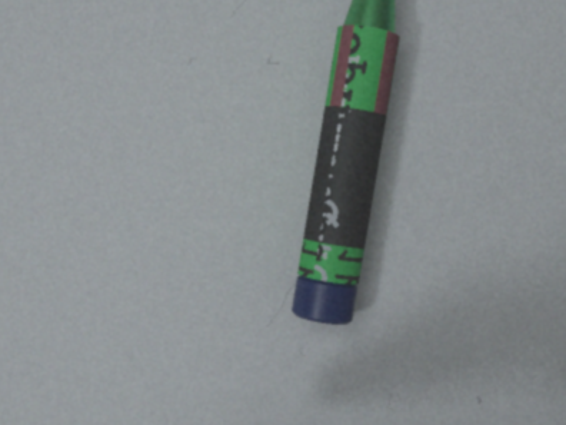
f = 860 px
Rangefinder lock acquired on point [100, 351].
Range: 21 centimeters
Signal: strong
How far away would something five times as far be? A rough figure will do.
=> 105 centimeters
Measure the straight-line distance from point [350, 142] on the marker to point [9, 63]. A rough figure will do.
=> 8 centimeters
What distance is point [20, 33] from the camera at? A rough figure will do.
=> 20 centimeters
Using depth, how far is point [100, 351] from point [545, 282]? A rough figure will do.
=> 12 centimeters
